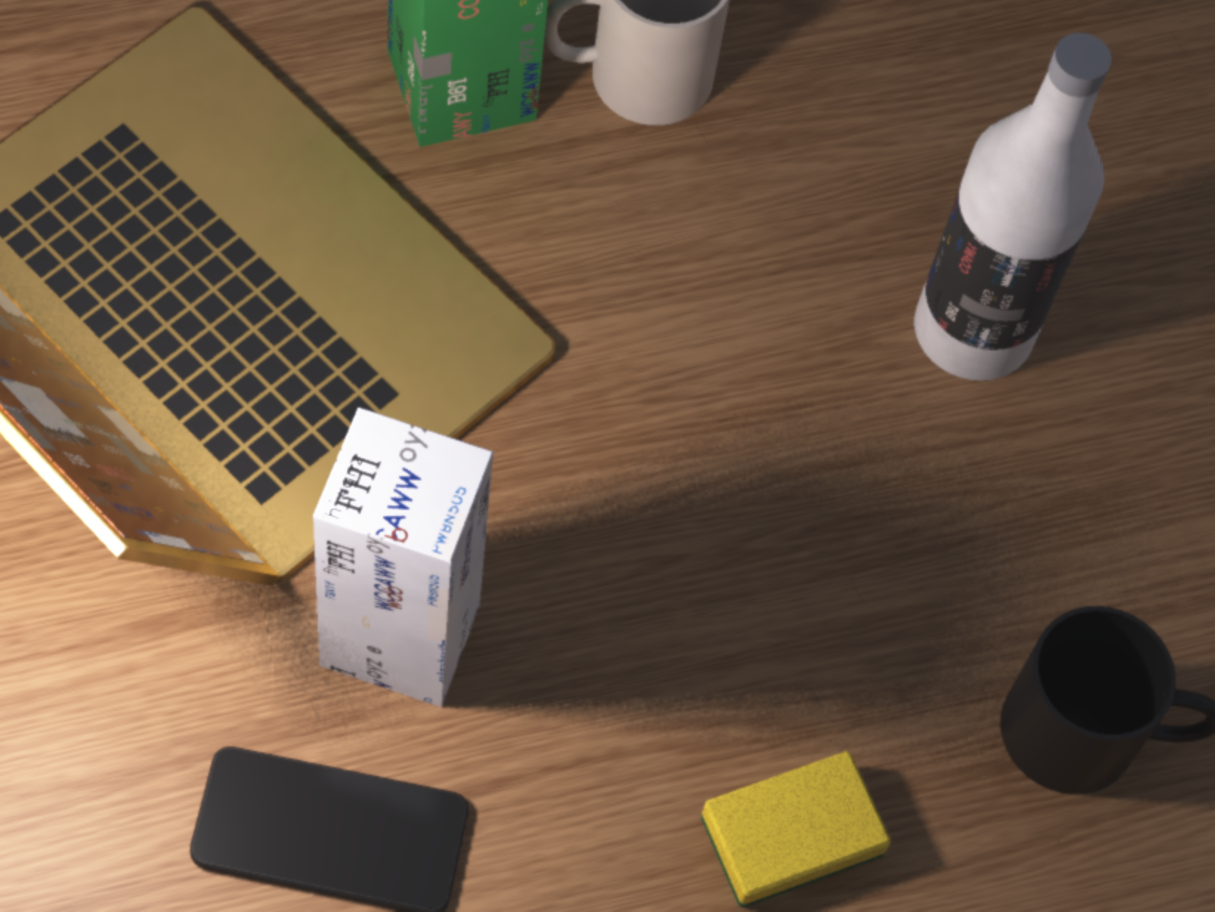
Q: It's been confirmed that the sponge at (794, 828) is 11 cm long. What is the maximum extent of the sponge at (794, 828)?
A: 11 cm
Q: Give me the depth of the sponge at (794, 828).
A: 185 cm
